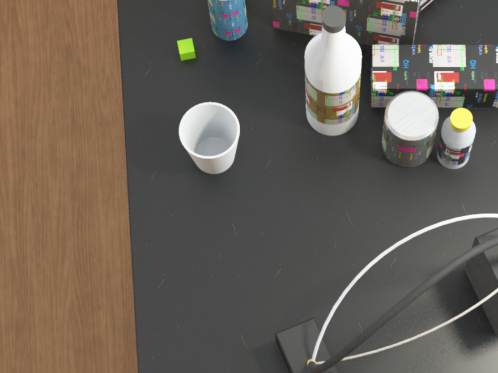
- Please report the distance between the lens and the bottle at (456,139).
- 1.92 metres
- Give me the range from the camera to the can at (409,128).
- 1.92 metres
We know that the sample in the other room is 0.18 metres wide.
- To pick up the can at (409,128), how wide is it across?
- 0.07 metres
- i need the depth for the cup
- 2.03 metres
